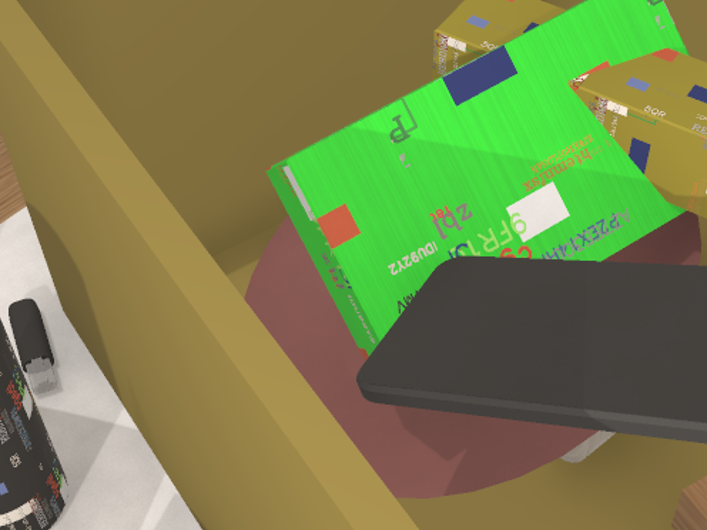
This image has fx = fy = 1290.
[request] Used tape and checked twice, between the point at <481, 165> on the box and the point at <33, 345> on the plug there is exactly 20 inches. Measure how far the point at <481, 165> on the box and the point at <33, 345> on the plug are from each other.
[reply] 20 inches
